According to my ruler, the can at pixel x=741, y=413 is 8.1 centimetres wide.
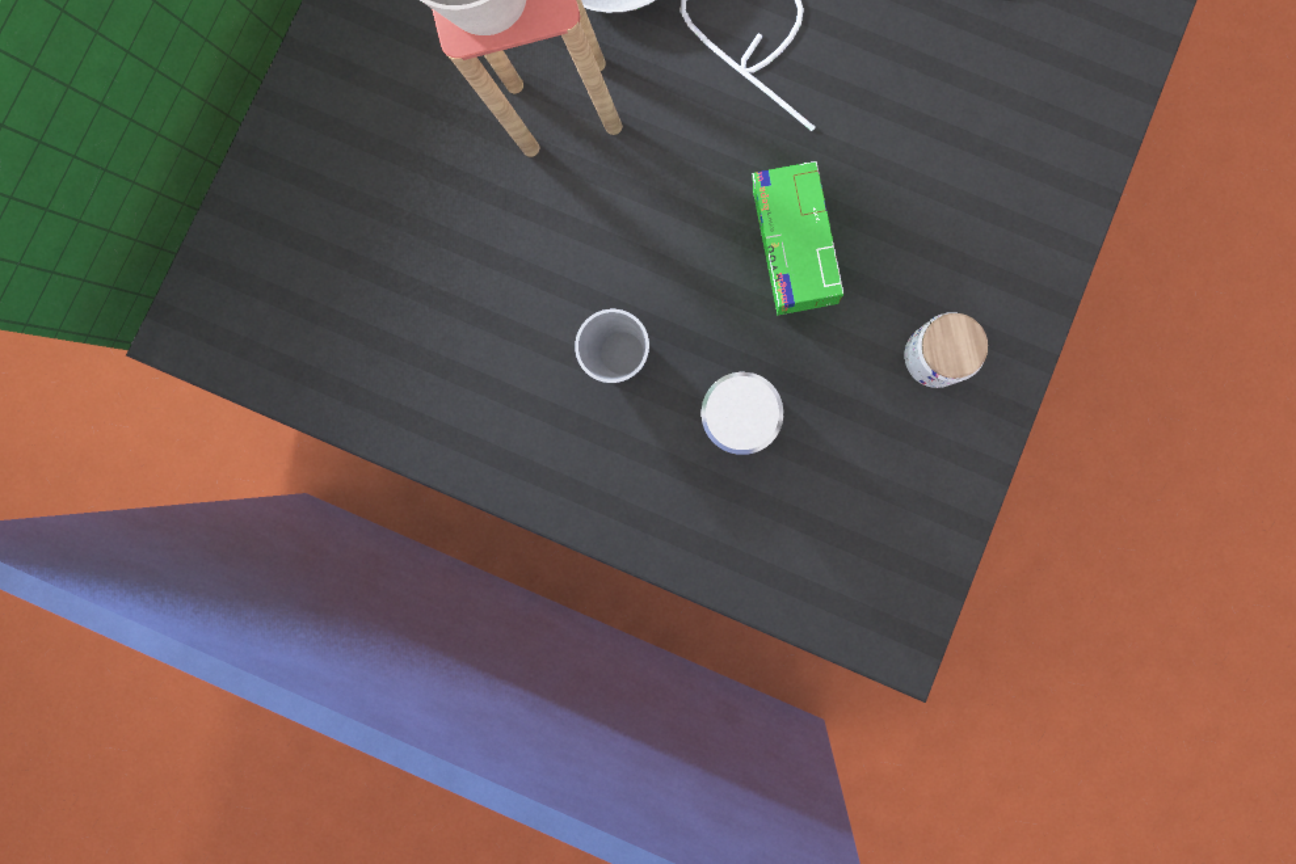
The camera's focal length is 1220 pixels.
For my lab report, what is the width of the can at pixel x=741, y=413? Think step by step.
Actual span = 8.1 cm, as given
Answer: 8.1 cm
